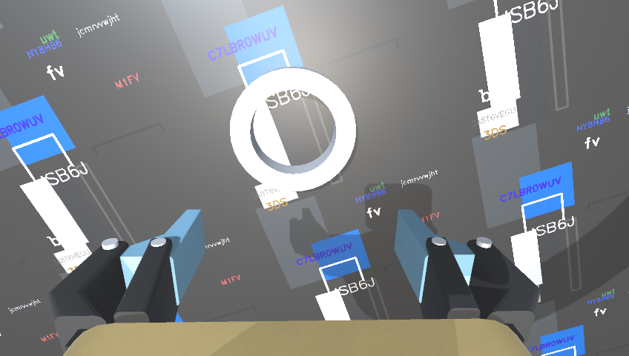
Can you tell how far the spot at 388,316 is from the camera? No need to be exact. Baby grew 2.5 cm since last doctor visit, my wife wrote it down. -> 42 cm
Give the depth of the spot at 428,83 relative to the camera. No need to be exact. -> 32 cm
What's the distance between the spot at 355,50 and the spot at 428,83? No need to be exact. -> 7 cm
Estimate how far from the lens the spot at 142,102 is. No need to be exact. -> 32 cm
